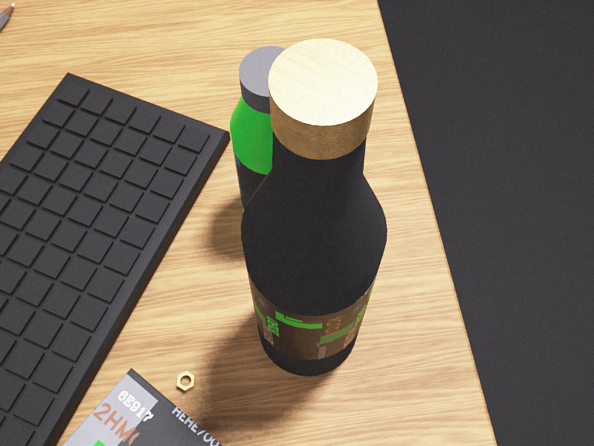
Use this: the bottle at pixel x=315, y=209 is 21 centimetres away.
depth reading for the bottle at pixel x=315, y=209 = 21 centimetres
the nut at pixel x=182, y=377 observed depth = 37 centimetres
